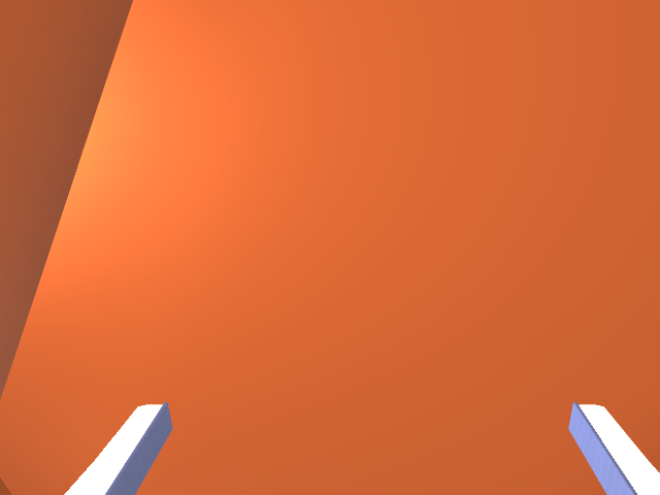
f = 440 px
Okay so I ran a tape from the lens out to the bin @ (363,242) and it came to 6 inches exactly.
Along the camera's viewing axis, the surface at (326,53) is 5.3 inches out.
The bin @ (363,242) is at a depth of 6 inches.
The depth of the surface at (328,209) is 5.9 inches.
